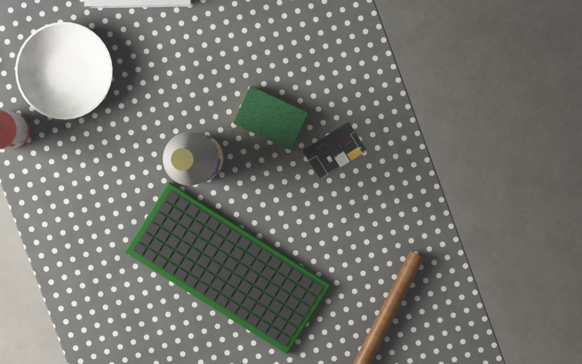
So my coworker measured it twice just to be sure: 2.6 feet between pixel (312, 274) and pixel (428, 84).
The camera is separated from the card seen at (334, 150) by 6.1 feet.
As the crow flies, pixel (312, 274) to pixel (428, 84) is 2.6 feet.
